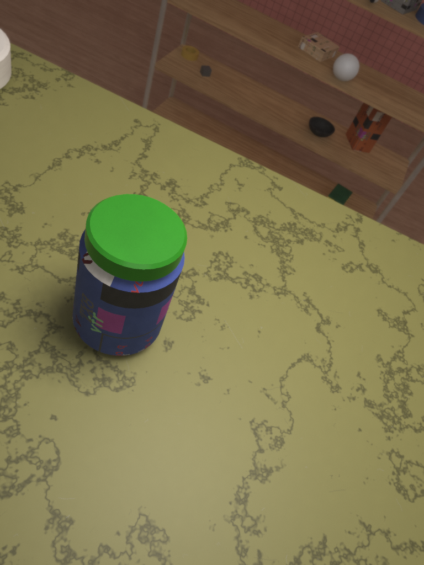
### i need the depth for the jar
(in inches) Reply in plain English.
I'd say 10.6 inches.

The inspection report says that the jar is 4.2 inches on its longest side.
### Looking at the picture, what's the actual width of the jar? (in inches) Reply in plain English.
2.3 inches wide.

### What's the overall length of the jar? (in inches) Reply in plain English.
4.2 inches.

